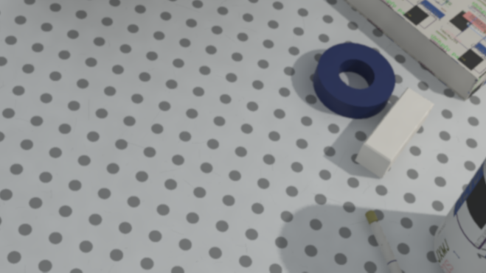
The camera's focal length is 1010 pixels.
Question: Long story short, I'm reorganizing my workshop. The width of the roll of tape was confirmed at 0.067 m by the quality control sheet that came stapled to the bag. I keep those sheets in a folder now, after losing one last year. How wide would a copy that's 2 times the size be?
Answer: That comes to 0.134 m.

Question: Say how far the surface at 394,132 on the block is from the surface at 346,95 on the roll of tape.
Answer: I get 0.054 m.

